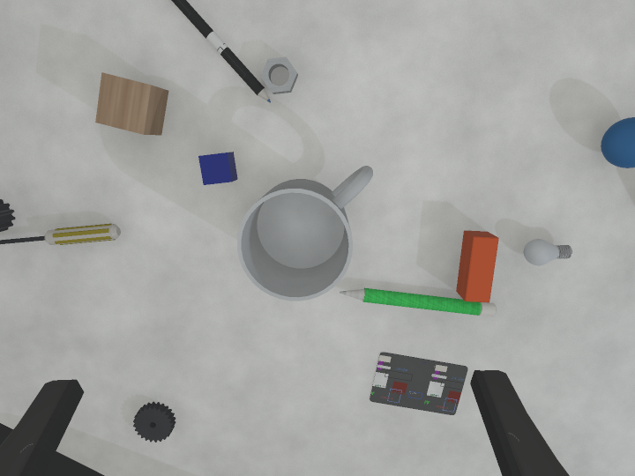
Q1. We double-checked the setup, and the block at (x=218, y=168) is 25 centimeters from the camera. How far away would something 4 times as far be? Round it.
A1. 100 centimeters

